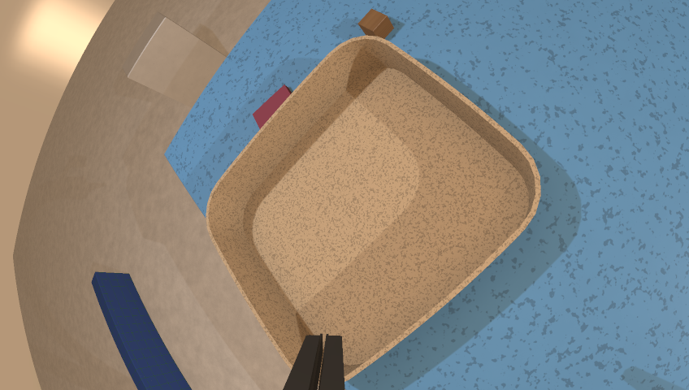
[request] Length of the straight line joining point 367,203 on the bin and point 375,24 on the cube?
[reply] 21.7 centimetres
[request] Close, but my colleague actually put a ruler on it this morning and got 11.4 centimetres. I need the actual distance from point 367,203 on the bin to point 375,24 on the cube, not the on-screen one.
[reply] 11.4 centimetres
